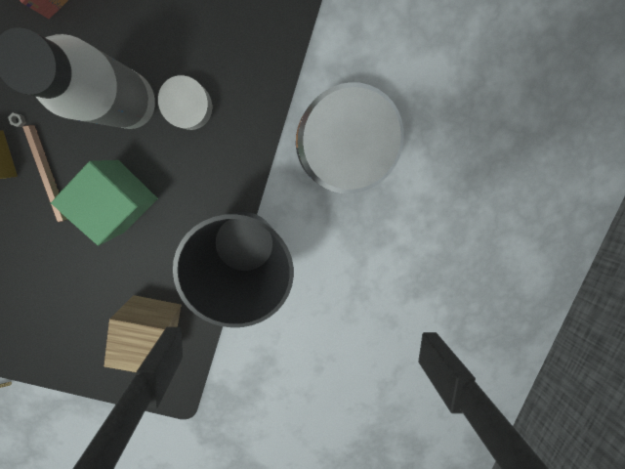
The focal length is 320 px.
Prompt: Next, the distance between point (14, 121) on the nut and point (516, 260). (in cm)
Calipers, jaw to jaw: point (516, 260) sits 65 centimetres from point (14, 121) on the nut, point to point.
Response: 65 cm

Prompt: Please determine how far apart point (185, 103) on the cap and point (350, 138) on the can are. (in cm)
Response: 18.2 cm

